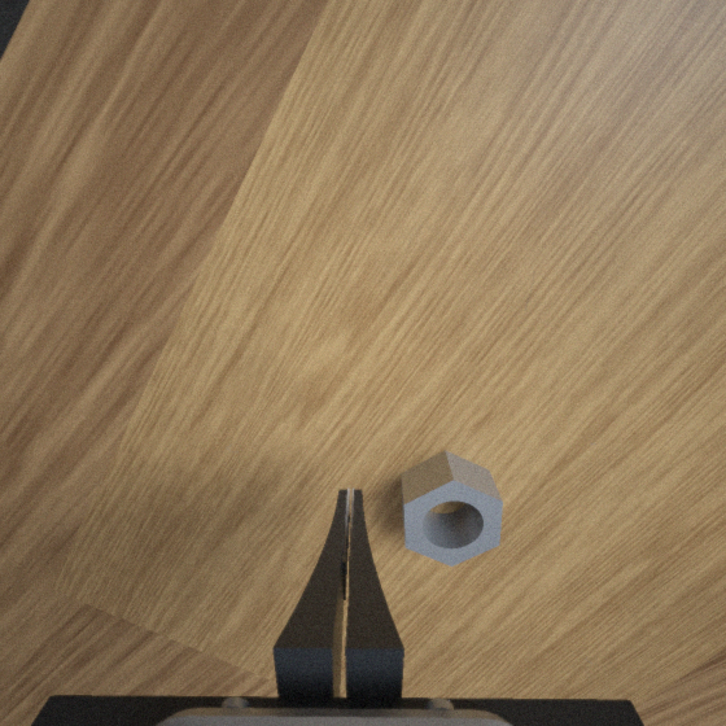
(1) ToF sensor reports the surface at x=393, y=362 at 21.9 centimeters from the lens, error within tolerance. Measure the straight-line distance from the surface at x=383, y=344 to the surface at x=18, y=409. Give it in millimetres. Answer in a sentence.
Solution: It comes to 219 mm.
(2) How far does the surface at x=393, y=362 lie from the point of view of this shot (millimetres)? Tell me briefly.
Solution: Depth: 219 mm.
